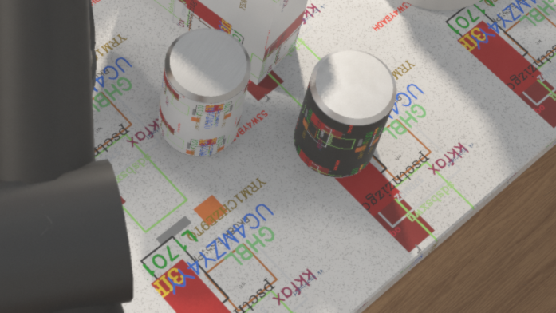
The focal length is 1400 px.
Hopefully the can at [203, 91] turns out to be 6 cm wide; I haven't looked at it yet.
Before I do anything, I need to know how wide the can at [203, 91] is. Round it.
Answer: About 7 cm.
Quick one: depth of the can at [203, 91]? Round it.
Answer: About 118 cm.
